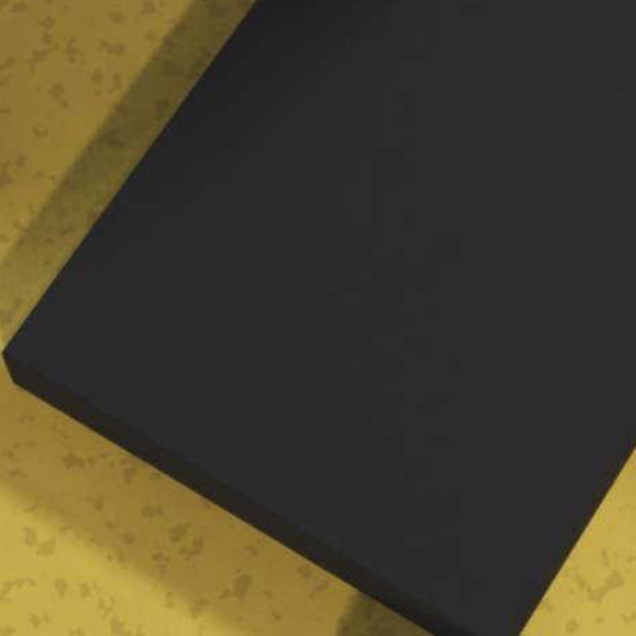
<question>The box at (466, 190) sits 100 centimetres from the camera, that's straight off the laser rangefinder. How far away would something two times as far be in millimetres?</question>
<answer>2000 mm.</answer>
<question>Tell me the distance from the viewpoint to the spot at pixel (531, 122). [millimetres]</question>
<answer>1009 mm.</answer>
